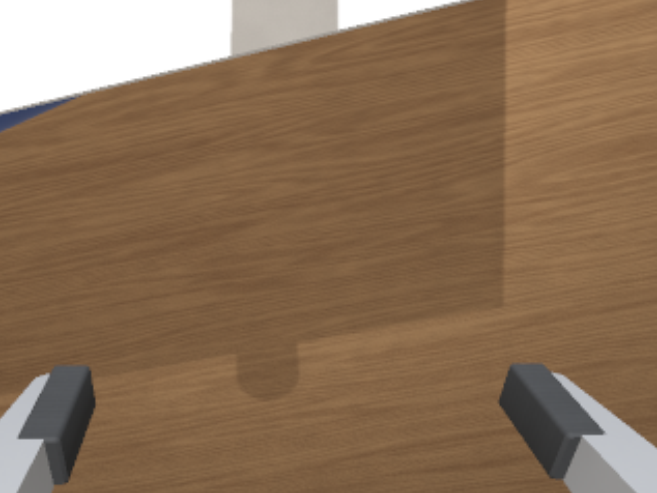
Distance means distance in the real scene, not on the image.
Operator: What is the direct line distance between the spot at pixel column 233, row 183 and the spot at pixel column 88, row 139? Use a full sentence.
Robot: Measured in 3D, the distance from the spot at pixel column 233, row 183 to the spot at pixel column 88, row 139 is 12.8 in.
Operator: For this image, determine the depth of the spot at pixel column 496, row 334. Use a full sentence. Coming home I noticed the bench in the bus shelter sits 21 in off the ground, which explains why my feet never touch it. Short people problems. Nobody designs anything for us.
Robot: In camera coordinates, the spot at pixel column 496, row 334 has a depth of 52.6 in.
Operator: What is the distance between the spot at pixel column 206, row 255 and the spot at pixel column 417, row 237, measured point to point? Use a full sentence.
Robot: The direct distance between the spot at pixel column 206, row 255 and the spot at pixel column 417, row 237 works out to 19.7 in.
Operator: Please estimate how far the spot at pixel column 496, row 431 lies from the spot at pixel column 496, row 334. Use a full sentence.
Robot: Taking depth into account, the spot at pixel column 496, row 431 and the spot at pixel column 496, row 334 are 13.8 in apart.
